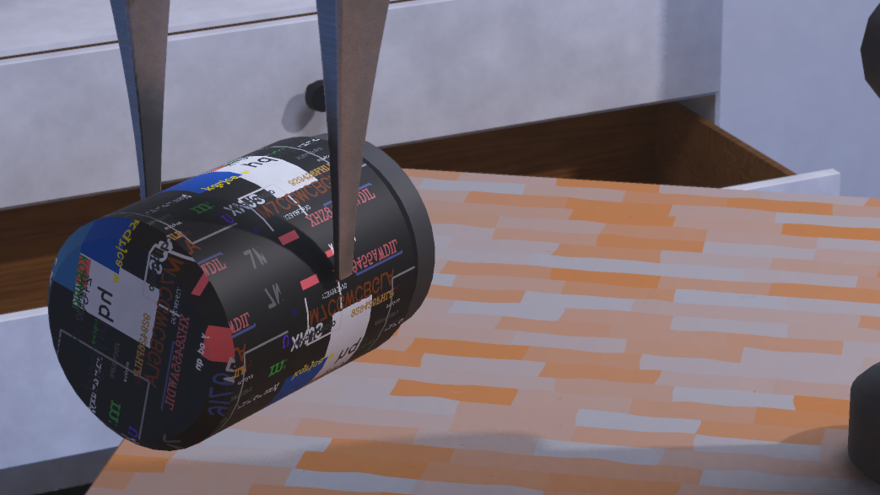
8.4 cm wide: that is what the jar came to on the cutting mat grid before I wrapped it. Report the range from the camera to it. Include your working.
True span: about 8.4 cm (given)
Endpoints: (189, 179), (295, 390)
Apparent span = sqrt((295 - 189)^2 + (390 - 179)^2) = 236 px
Focal length: about 3030 px
Distance = focal length * true span / apparent span = 3030 * 8.4 / 236 = 107.8 cm
